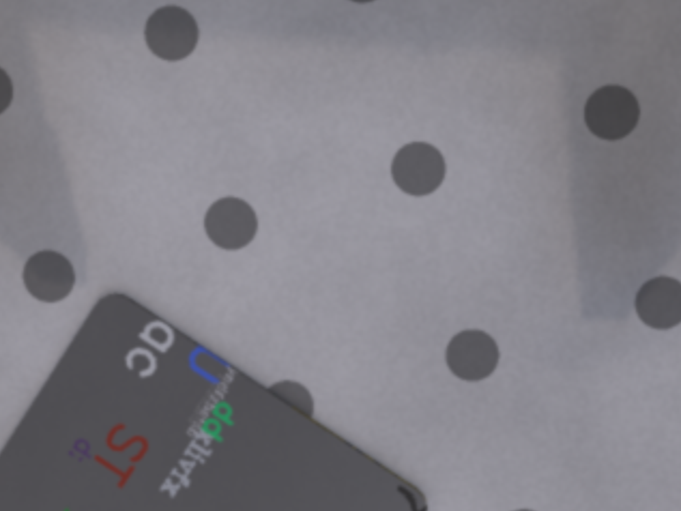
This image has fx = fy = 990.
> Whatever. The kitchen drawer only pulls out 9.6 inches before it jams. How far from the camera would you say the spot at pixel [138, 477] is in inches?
5.5
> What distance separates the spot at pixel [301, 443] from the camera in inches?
5.4
